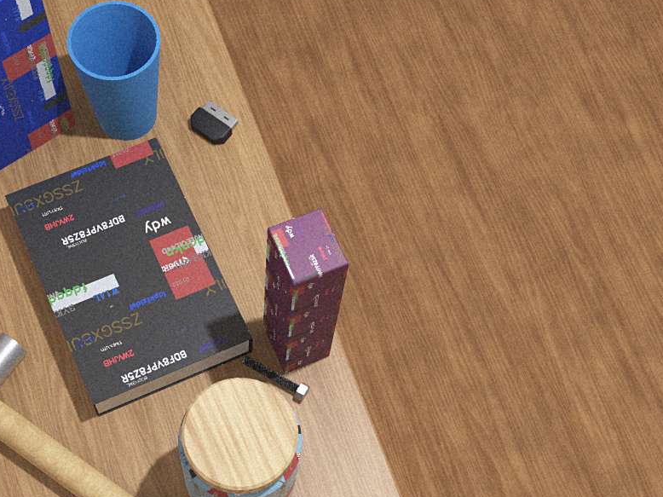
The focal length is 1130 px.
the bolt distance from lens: 35 in
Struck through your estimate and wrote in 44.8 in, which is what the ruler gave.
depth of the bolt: 44.8 in
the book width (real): 6.7 in
